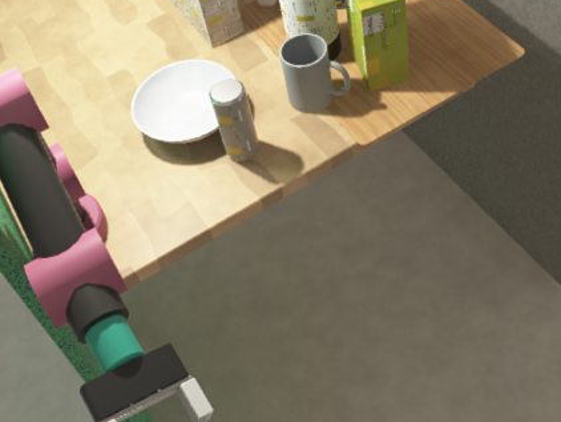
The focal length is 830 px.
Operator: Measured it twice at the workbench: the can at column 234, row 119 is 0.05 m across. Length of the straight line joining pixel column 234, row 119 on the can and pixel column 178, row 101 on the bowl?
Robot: Roughly 0.2 m.
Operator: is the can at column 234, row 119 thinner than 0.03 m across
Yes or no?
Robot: No.
